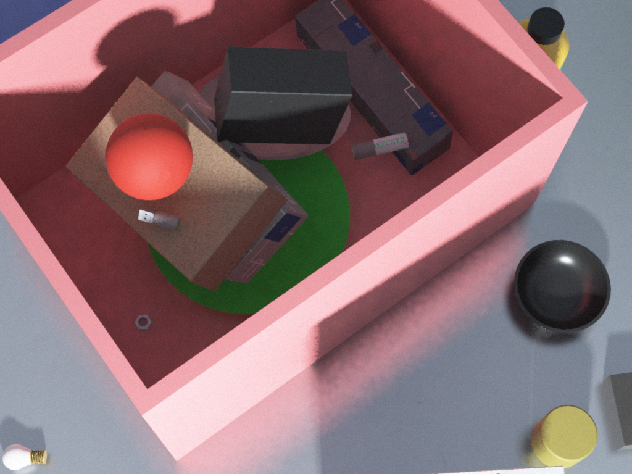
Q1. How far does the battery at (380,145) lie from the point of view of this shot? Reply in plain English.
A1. The camera sees the battery at (380,145) at a depth of 1036 millimetres.

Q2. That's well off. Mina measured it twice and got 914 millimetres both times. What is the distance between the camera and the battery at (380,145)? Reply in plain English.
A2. In camera coordinates, the battery at (380,145) has a depth of 914 millimetres.

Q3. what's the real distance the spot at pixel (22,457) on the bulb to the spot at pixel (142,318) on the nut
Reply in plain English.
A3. Measured point to point, the spot at pixel (22,457) on the bulb and the spot at pixel (142,318) on the nut are 138 millimetres apart.

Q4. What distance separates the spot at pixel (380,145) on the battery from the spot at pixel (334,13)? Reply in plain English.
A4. The vector from the spot at pixel (380,145) on the battery to the spot at pixel (334,13) has a length of 128 millimetres.

